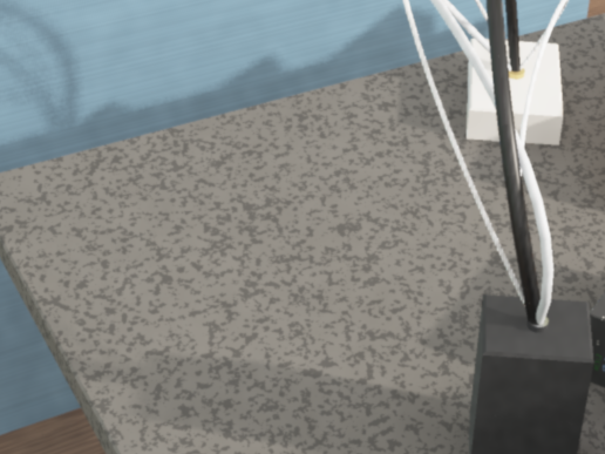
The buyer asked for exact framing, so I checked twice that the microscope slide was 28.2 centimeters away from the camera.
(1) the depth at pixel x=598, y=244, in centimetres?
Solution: 120.8 centimeters
